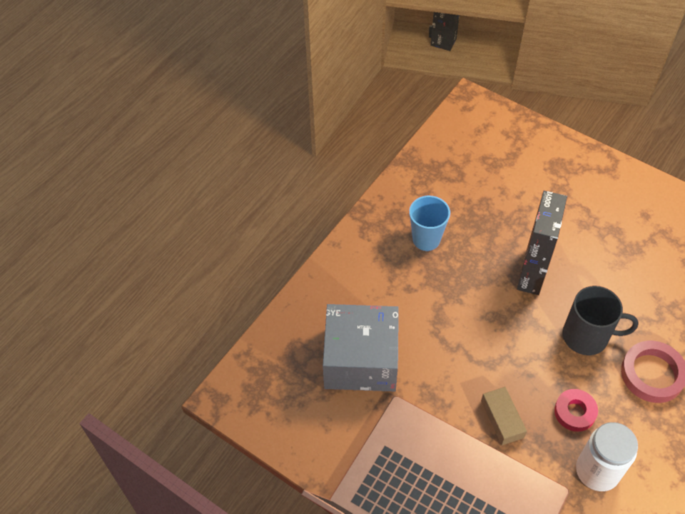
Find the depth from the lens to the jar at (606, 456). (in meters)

1.36 meters

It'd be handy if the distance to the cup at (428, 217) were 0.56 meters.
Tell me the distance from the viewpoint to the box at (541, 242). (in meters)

1.53 meters

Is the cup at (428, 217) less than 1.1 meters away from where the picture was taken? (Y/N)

N

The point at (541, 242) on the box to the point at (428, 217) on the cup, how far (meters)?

0.27 meters

